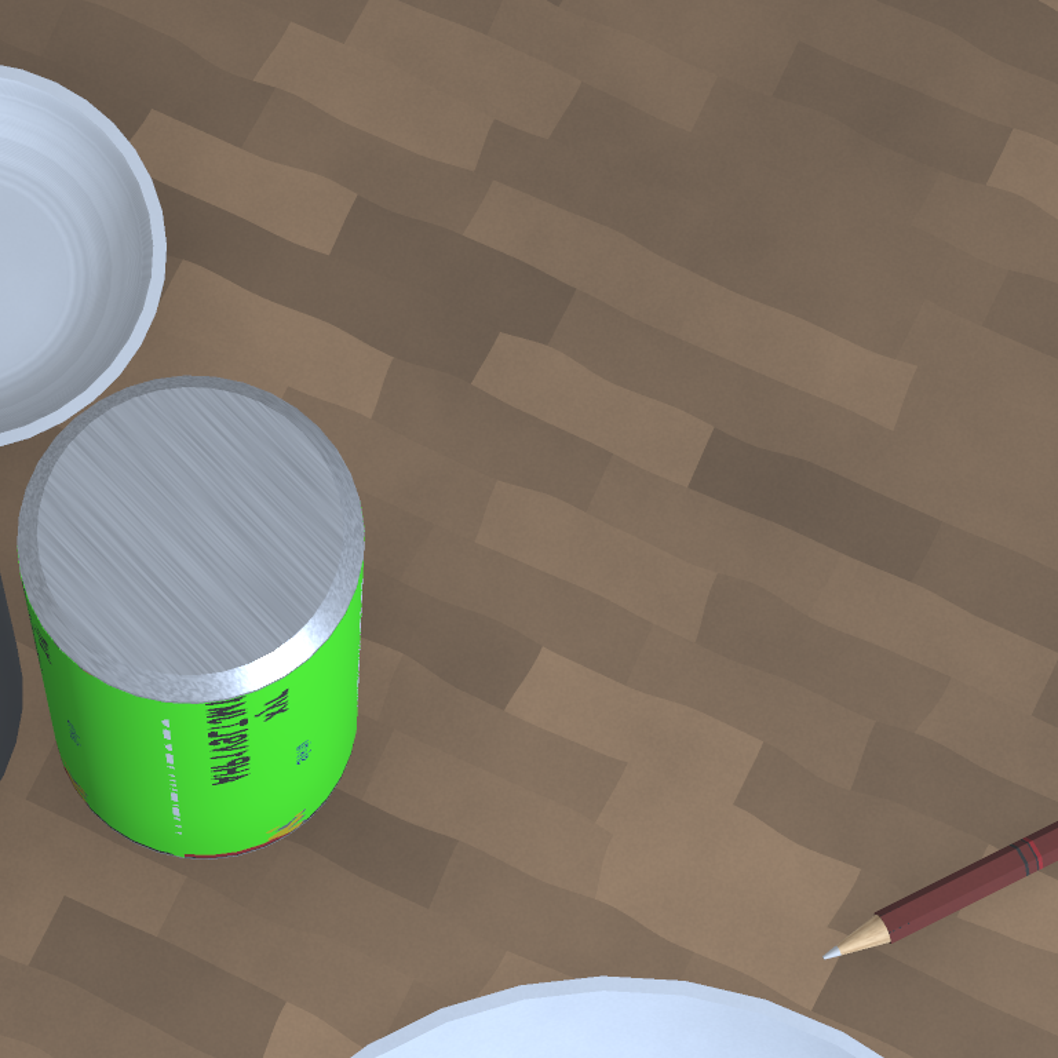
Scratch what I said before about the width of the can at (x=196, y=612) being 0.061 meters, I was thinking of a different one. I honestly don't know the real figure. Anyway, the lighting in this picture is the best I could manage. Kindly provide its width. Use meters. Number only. 0.064
